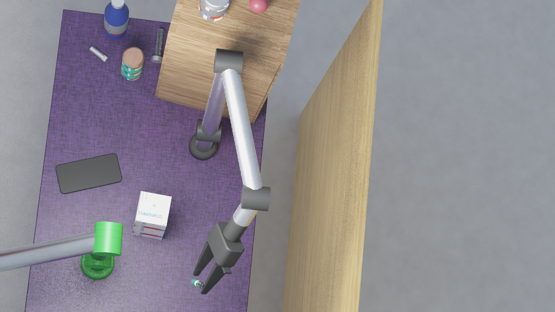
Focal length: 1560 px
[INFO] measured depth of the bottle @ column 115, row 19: 3.79 m
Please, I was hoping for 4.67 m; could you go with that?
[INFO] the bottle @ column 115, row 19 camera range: 3.79 m
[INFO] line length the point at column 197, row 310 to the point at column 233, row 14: 0.82 m
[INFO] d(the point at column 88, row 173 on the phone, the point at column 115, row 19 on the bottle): 0.39 m
